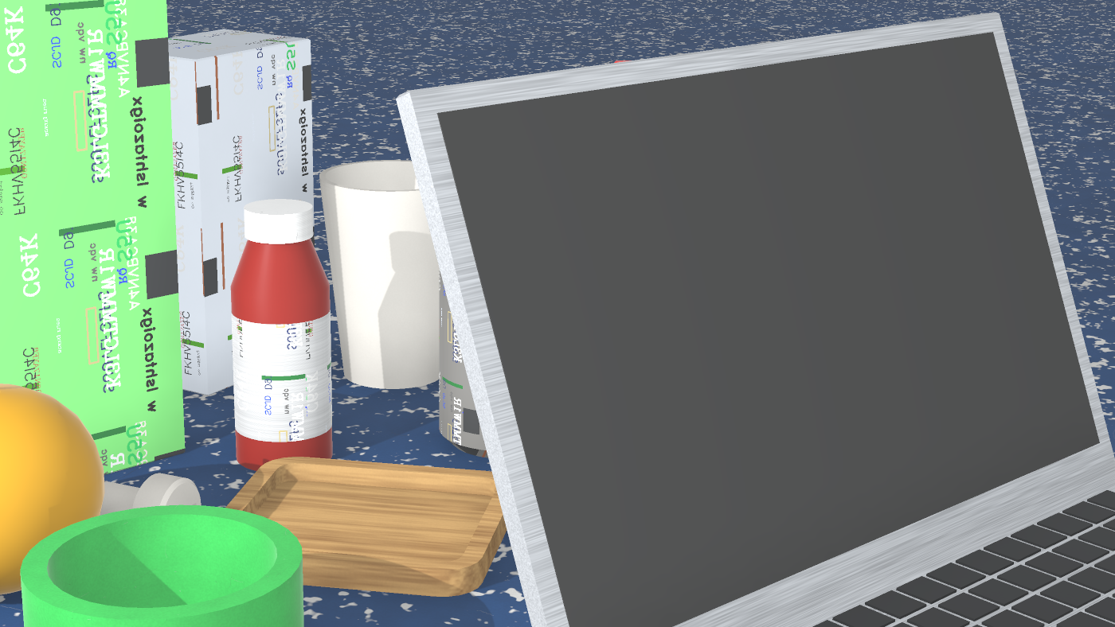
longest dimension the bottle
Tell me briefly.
around 11.5cm
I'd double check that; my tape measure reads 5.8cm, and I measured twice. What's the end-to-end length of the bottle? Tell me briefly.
From what you told me, 5.8cm.
